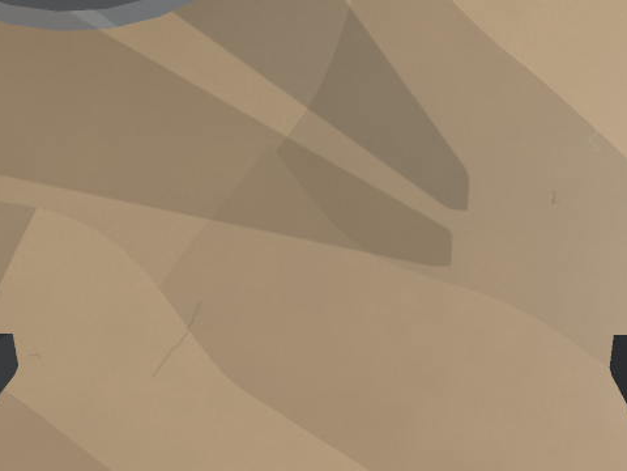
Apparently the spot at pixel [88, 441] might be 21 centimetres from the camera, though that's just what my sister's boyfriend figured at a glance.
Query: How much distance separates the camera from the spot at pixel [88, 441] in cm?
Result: about 17.6 centimetres
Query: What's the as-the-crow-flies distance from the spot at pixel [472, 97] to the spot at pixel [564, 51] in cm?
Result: about 1.9 centimetres
